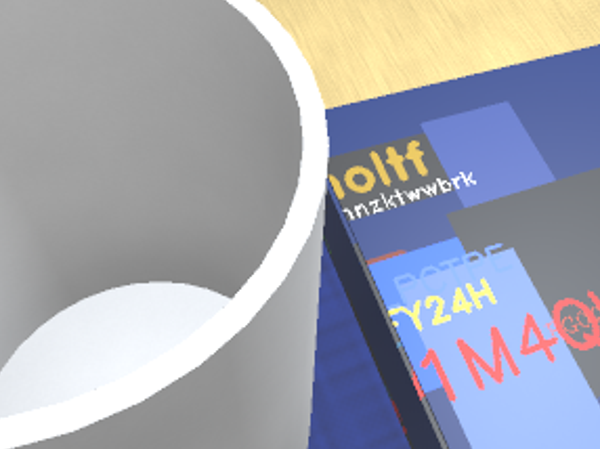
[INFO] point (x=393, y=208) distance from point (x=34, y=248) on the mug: 7.5 centimeters.
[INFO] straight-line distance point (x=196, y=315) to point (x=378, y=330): 4.4 centimeters.
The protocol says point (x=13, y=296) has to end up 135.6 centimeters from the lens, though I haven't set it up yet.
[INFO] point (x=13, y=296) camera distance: 17.4 centimeters.
